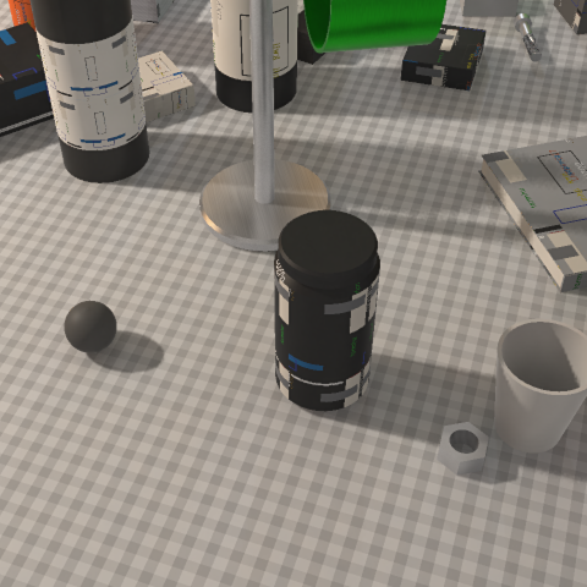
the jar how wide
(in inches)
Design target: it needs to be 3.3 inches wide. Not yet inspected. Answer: 2.7
